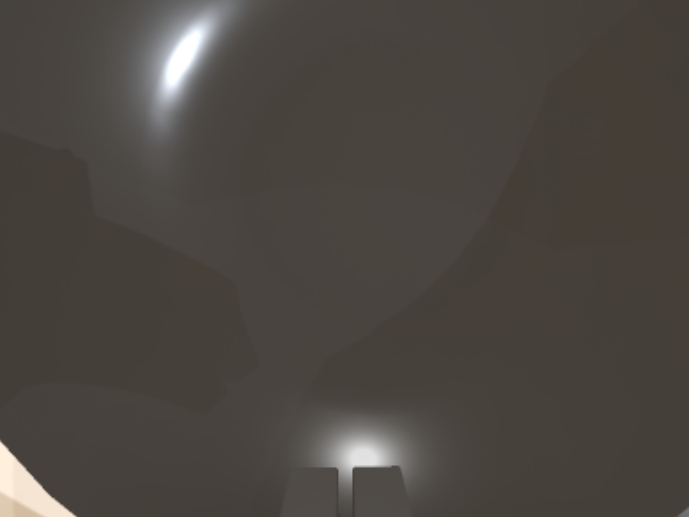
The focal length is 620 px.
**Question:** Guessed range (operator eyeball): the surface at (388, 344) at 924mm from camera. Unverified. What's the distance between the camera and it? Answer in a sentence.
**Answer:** The depth of the surface at (388, 344) is 153mm.

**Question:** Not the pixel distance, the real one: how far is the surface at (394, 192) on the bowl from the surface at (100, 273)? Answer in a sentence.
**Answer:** The Euclidean distance from the surface at (394, 192) on the bowl to the surface at (100, 273) measures 68mm.

